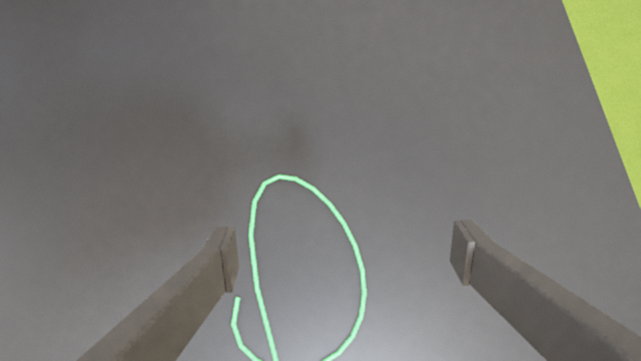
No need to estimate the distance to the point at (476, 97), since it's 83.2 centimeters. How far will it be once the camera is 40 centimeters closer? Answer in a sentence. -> That would be 43.2 centimeters.
